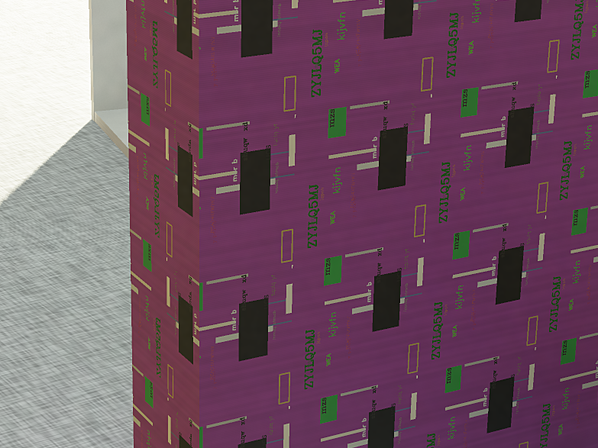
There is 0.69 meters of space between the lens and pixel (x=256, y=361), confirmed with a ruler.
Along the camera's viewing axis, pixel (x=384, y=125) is 0.68 meters out.
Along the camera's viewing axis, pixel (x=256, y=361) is 0.69 meters out.
